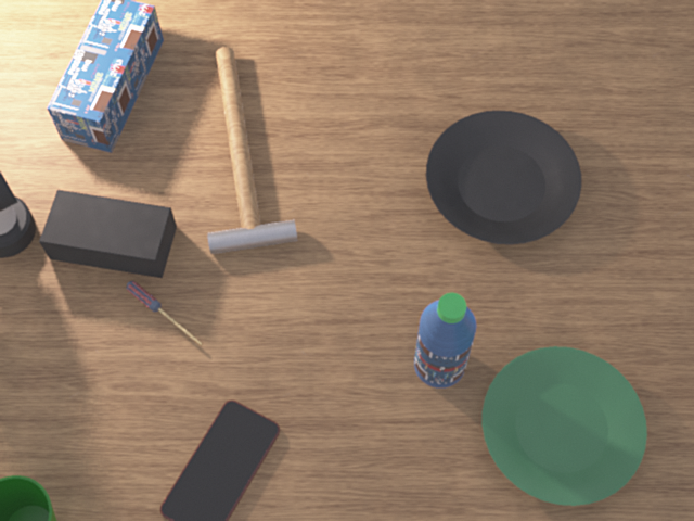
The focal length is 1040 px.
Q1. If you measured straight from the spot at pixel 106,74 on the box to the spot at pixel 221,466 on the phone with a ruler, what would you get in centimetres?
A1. 52.8 cm

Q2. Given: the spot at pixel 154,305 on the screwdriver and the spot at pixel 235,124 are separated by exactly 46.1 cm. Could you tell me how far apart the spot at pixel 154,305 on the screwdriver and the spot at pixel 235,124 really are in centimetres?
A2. 46.1 cm

